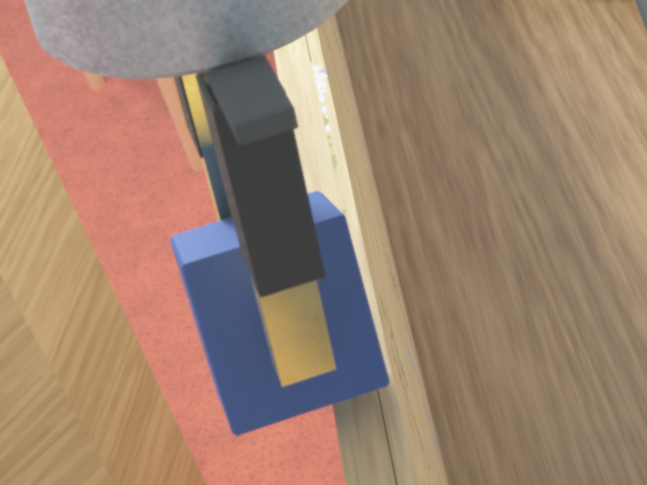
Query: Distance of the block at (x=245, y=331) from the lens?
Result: 15.3 inches.
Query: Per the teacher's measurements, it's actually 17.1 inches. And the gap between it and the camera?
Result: 17.1 inches.
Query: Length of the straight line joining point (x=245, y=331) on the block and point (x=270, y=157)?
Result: 3.5 inches.
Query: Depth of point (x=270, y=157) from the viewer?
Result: 14.2 inches.
